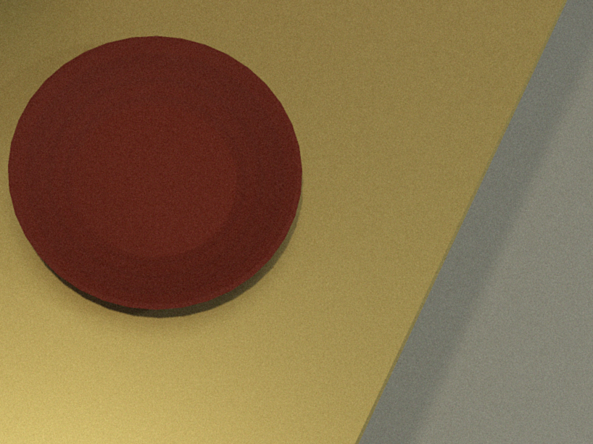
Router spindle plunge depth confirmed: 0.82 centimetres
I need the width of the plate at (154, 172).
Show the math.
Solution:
Distance from the camera ≈ 79.0 cm
Opposite edges: (8, 173), (301, 173)
Size in pixels = 301 - 8 = 293 px
Focal length ≈ 1410 px
Real size = distance from the camera * size in pixels / focal length = 79.0 * 293 / 1410 = 16.4 cm
